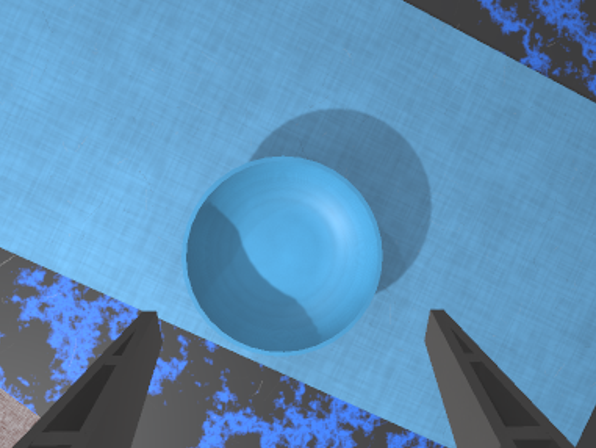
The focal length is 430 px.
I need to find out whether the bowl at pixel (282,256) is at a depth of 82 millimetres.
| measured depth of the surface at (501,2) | 323 millimetres |
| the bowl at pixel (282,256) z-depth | 318 millimetres |
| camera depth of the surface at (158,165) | 314 millimetres |
